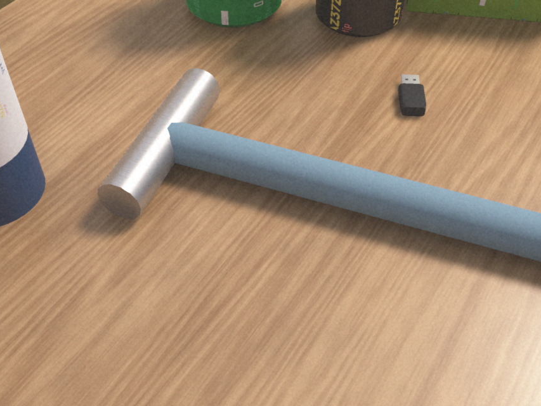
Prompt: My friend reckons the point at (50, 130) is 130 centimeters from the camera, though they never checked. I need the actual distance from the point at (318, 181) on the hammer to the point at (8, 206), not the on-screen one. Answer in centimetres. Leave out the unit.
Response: 17.1

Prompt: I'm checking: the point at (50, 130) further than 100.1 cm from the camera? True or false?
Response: False

